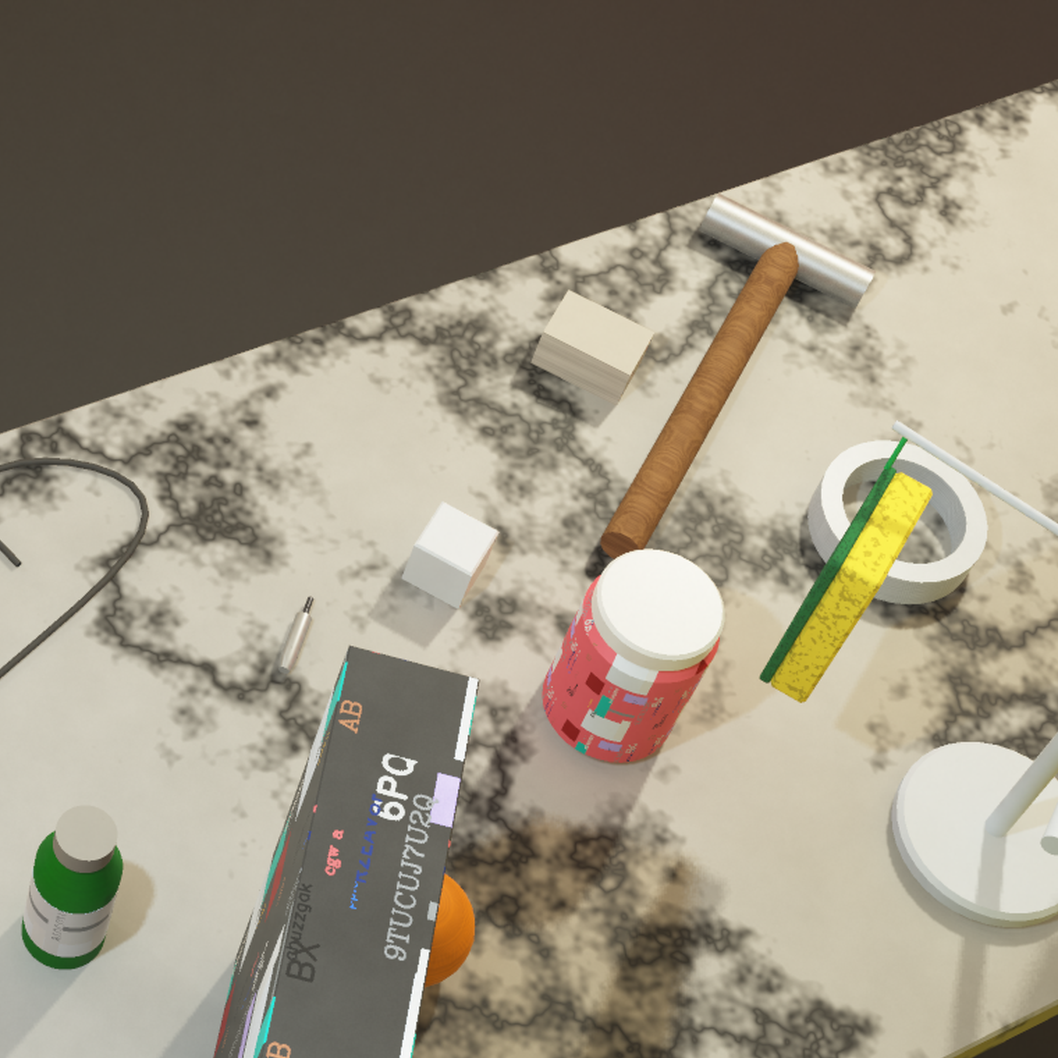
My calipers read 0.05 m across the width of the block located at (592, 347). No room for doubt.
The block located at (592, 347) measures 0.05 m across.
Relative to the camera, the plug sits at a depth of 1.24 m.
